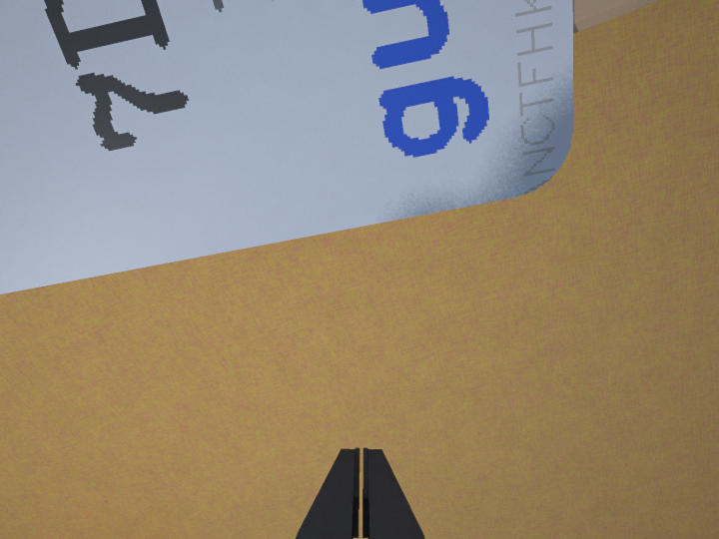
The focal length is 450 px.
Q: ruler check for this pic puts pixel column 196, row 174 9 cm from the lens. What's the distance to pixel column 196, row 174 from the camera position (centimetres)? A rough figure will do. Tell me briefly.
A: 9 cm from the camera.
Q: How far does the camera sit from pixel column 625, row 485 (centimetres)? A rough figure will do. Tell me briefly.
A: Depth: 107 cm.
